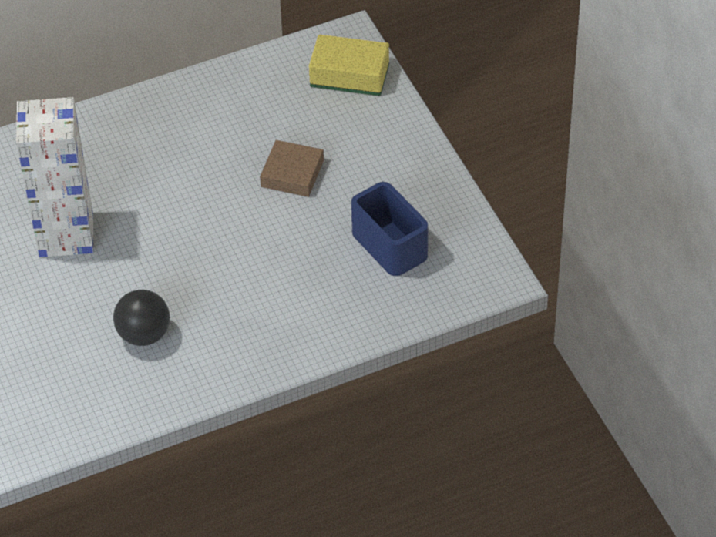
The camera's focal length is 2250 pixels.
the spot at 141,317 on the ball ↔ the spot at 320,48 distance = 50 centimetres.
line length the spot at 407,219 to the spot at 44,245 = 44 centimetres.
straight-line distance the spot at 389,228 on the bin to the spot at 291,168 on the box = 15 centimetres.
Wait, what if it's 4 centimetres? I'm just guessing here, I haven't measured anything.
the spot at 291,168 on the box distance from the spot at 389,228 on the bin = 15 centimetres.
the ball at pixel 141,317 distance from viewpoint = 261 centimetres.
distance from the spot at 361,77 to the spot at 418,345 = 41 centimetres.
